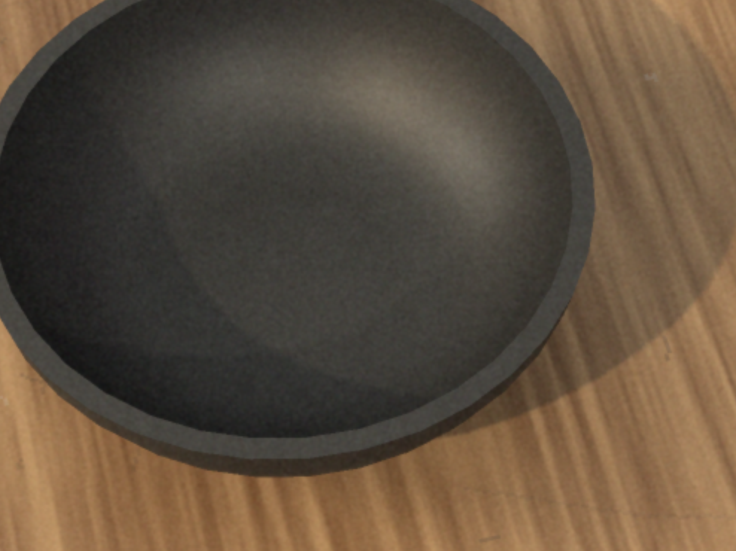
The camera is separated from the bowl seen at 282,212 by 36.6 cm.
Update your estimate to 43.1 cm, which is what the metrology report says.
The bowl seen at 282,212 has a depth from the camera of 43.1 cm.
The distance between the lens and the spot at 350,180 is 43.5 cm.
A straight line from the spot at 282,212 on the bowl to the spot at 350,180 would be 1.3 cm long.
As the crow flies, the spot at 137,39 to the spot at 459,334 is 7.3 cm.
